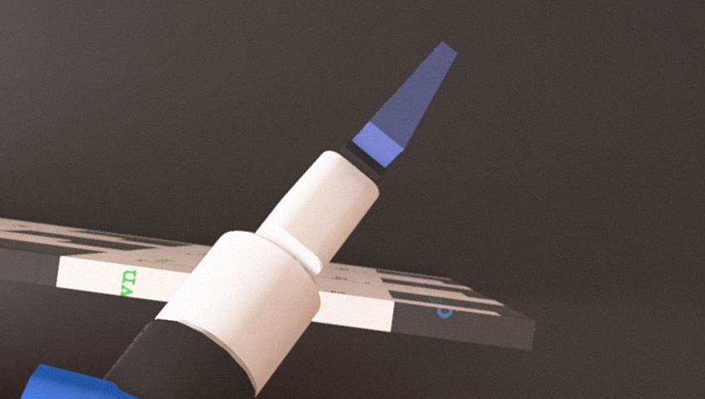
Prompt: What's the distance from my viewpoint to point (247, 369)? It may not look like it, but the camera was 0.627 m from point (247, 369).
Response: 0.627 m

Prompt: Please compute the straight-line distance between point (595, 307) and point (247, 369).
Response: 1.071 m

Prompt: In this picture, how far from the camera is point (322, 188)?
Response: 0.654 m

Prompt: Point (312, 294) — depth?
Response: 0.651 m

